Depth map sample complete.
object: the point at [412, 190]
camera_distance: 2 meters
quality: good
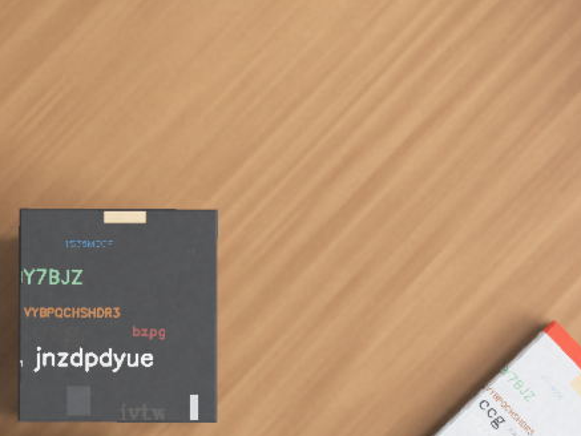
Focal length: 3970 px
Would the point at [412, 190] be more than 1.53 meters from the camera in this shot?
Yes.
